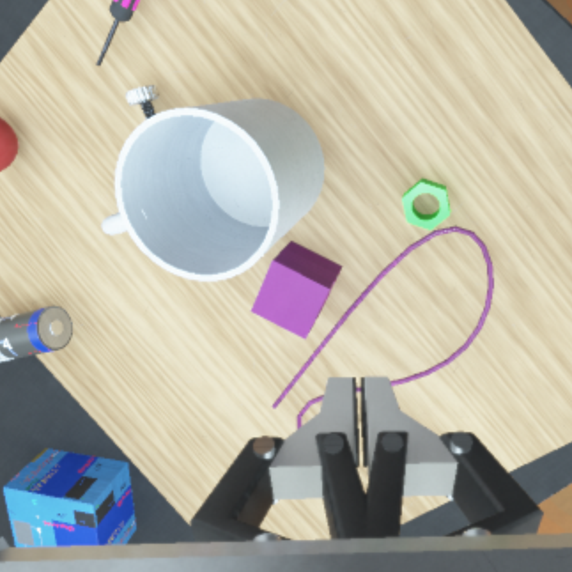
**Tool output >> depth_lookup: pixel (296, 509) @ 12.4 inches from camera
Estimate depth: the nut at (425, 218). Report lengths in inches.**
8.7

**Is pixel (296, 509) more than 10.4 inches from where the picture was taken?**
yes

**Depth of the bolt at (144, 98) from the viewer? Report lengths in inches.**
9.2

